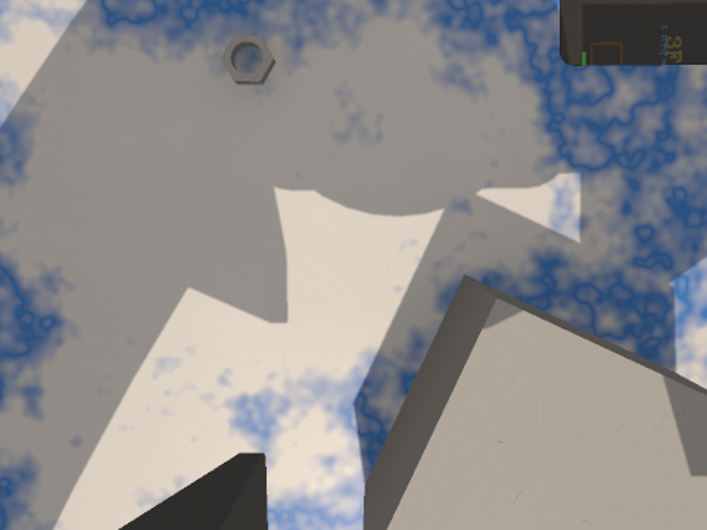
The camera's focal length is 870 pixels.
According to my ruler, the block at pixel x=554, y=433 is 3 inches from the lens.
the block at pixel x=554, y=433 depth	3 inches
